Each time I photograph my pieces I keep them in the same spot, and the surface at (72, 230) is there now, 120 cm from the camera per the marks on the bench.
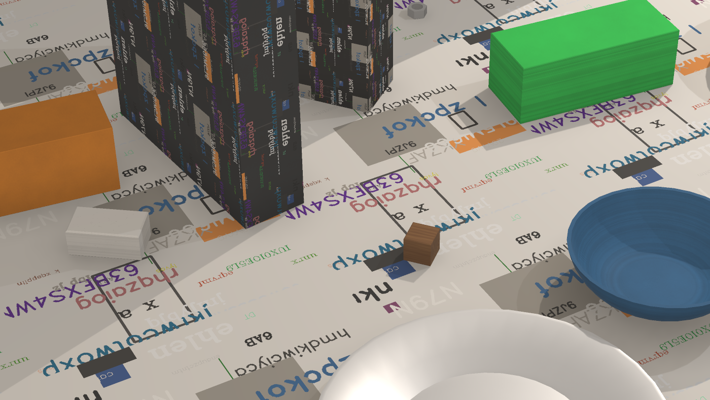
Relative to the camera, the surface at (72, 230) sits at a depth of 120 cm.
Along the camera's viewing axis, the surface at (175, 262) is 121 cm out.
